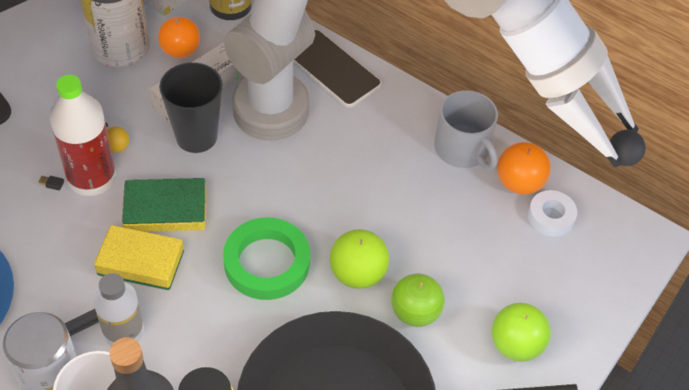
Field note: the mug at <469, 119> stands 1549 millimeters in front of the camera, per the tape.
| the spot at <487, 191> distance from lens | 1495 millimeters |
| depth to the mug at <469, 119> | 1549 millimeters |
